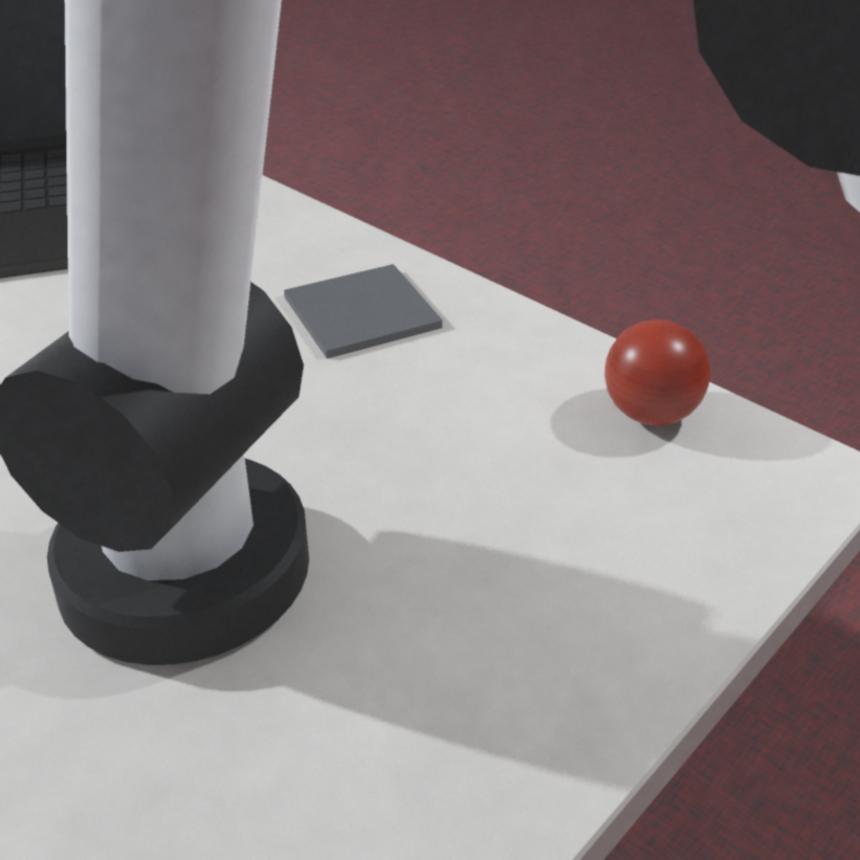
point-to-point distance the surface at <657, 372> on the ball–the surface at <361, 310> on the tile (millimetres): 247
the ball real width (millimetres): 66
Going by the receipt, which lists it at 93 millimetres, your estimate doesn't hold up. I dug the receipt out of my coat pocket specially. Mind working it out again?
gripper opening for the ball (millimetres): 93
